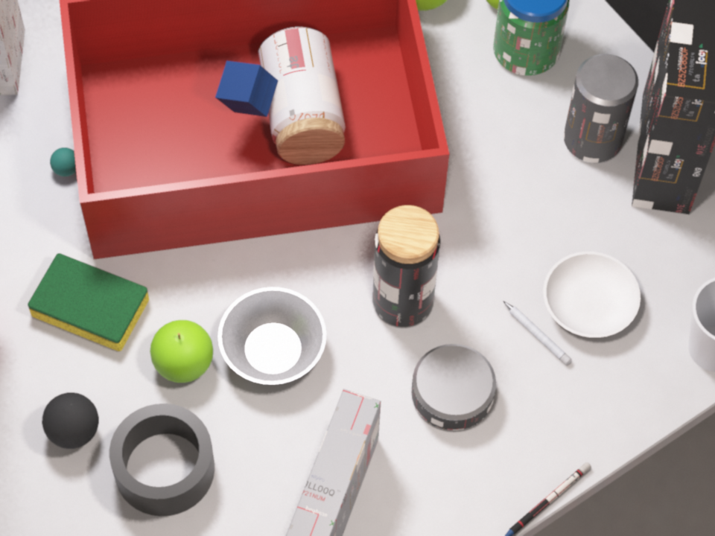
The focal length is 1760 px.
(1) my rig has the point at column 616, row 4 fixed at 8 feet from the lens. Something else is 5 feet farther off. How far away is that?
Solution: It works out to 13 feet.
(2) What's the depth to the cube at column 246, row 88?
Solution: That's 6 feet.
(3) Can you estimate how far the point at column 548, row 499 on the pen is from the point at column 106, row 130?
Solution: 2 feet
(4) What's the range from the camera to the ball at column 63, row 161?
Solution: The depth is 7 feet.
